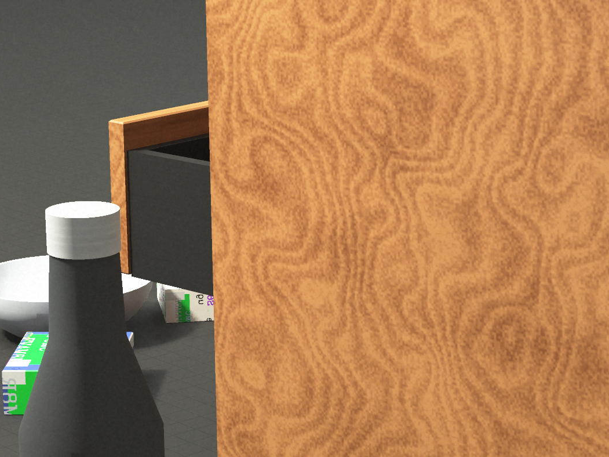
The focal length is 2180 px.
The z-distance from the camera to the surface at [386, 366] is 107.5 cm.
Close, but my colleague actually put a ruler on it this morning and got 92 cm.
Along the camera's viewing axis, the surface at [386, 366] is 92 cm out.
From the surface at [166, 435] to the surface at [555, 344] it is 32.5 cm.
